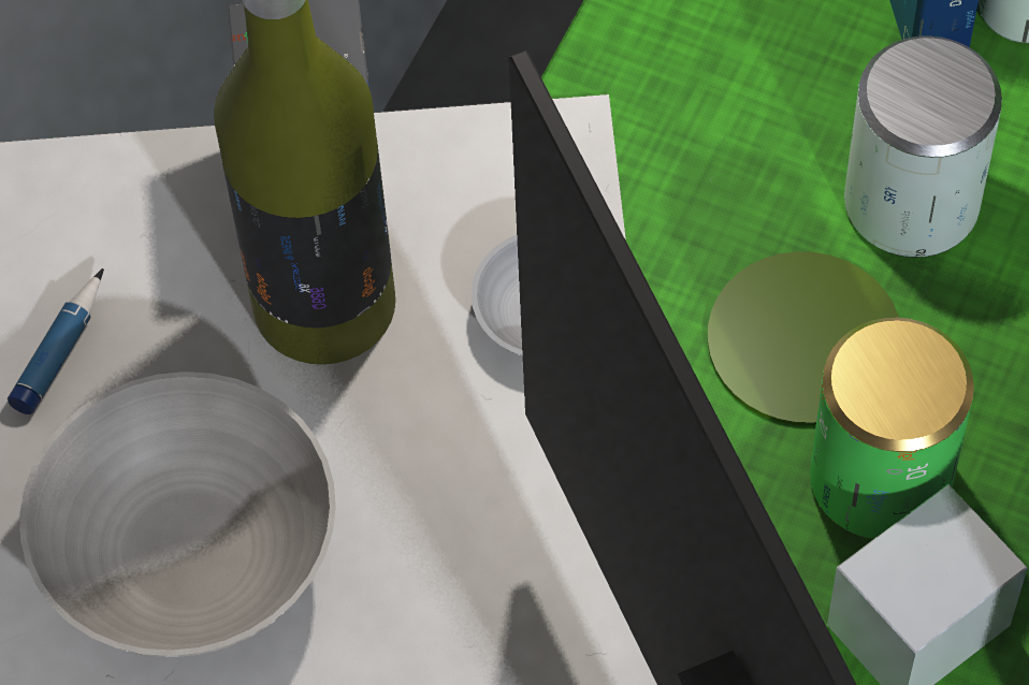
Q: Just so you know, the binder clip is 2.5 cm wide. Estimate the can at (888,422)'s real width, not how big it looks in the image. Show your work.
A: Distance ≈ 149.8 cm
Endpoints: (816, 418), (962, 438)
Size in pixels = √((962 - 816)² + (438 - 418)²) = 147 px
Focal length ≈ 3060 px
Physical size = distance · size in pixels / focal length = 149.8 · 147 / 3060 = 7.2 cm
